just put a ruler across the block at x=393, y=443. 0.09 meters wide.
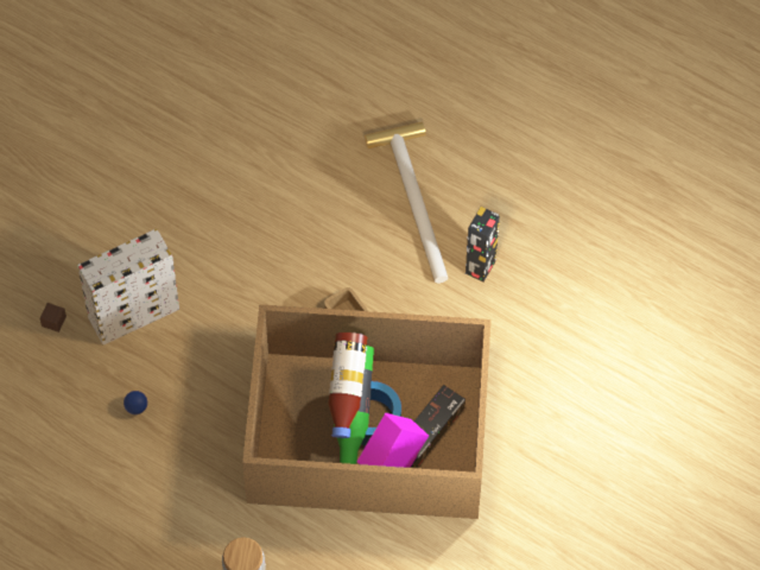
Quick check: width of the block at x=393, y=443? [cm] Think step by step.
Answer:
Physical span ≈ 9.0 cm (from the question)
Answer: 9.0 cm
